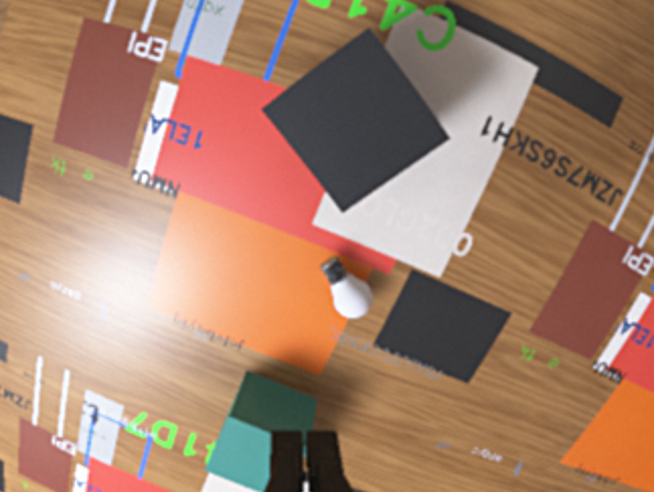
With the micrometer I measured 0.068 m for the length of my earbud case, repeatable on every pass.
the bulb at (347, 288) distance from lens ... 0.27 m.
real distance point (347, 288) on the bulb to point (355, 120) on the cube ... 0.099 m.
